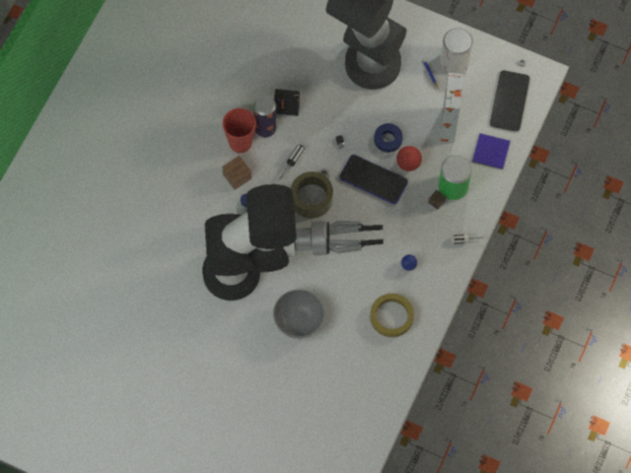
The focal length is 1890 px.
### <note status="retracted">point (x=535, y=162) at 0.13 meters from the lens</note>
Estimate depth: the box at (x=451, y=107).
roughly 4.48 meters

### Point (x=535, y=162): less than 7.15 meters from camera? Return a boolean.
true

